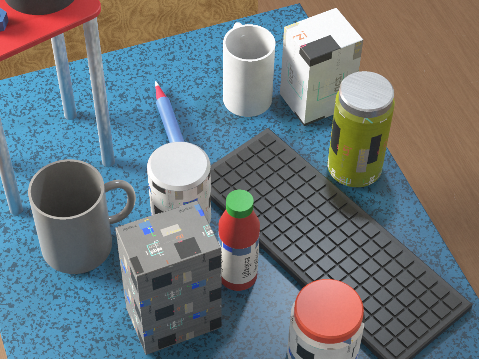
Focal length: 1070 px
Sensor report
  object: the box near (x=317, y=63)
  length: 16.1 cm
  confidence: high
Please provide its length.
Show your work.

Physical size = 16.1 cm (as stated)
So the length is 16.1 cm.
